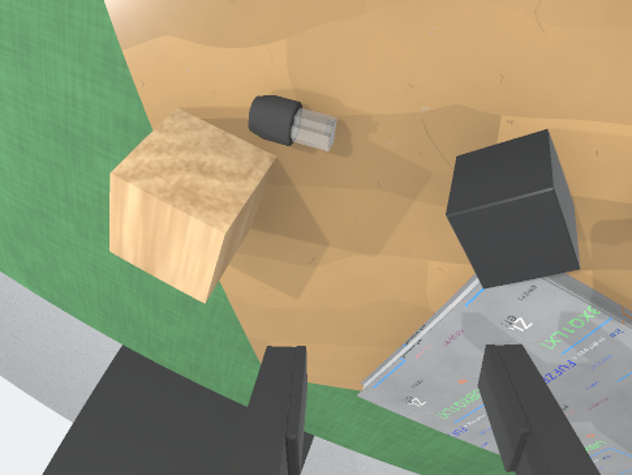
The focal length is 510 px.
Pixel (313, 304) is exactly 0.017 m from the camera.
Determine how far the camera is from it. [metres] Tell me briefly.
About 0.275 m, going by the photo. Is 0.017 m a typo?
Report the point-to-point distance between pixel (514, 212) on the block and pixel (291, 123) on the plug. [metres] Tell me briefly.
Roughly 0.086 m in a straight line.
